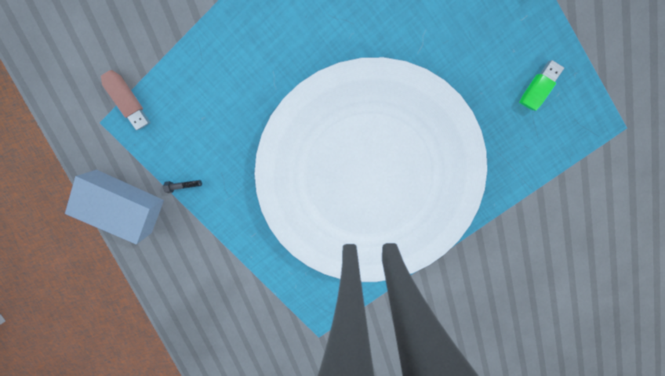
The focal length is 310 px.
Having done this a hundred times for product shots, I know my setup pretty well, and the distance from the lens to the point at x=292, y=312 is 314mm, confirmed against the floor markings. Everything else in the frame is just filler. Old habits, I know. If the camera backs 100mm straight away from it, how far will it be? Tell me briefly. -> That comes to 414mm.
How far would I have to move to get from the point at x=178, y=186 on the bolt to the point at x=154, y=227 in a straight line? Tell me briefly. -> 54mm
